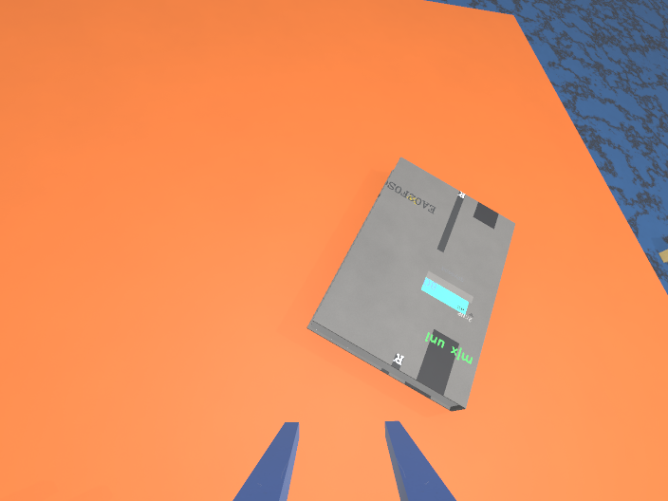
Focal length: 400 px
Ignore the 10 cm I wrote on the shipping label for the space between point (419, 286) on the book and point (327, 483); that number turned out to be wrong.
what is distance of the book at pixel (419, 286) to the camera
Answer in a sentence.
The camera is 29.4 cm from the book at pixel (419, 286).
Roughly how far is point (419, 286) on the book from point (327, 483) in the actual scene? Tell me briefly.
Just about 14.3 cm.
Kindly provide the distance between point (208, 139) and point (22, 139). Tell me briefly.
Around 12.7 cm.
